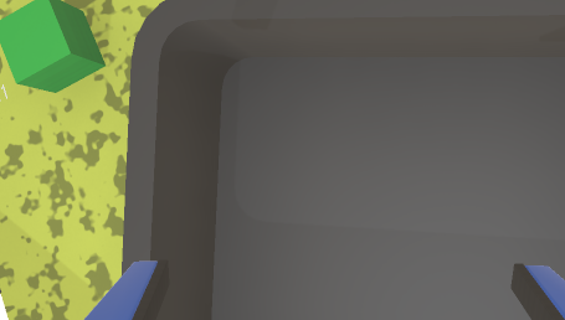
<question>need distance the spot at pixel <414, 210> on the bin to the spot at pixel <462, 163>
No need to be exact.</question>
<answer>2 cm</answer>
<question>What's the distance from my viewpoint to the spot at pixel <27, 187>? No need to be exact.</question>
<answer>23 cm</answer>
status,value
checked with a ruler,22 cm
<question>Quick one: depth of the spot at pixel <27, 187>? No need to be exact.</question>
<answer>22 cm</answer>
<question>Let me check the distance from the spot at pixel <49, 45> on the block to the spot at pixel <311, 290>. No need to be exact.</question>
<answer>11 cm</answer>
